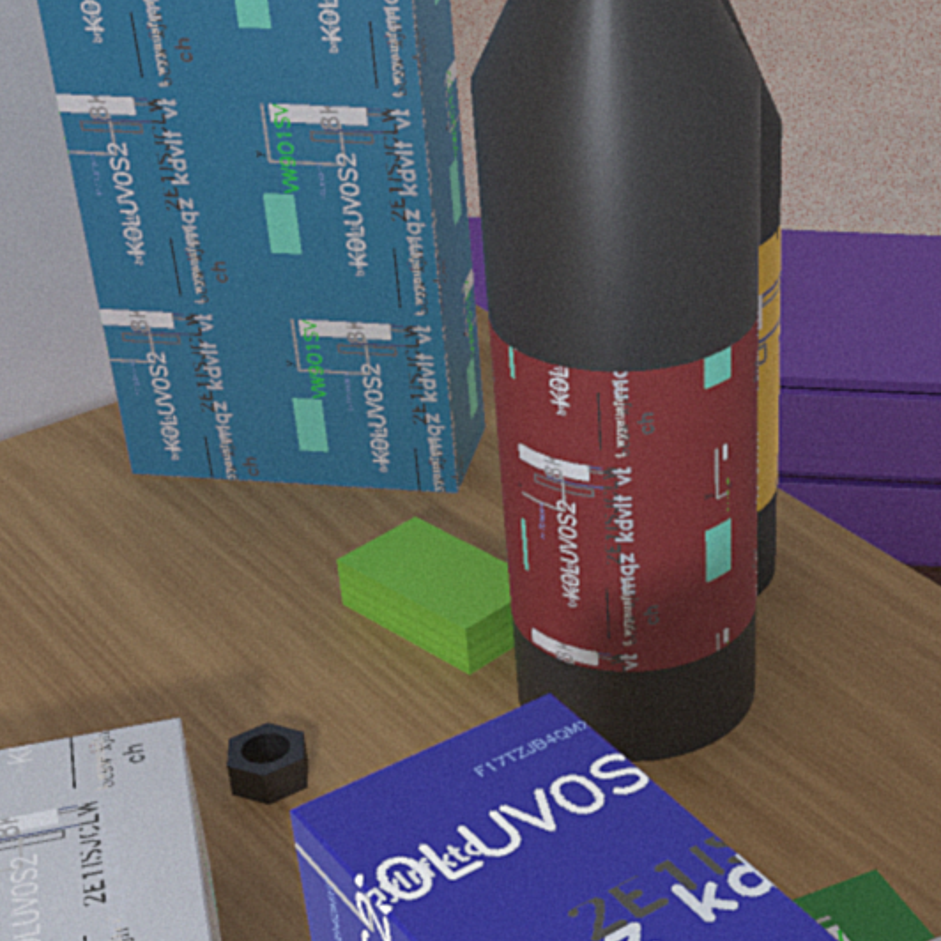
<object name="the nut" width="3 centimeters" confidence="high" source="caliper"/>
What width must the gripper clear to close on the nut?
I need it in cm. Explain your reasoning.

Real size ≈ 3.0 cm (your figure)
There's nothing to calculate: the width is 3.0 cm.
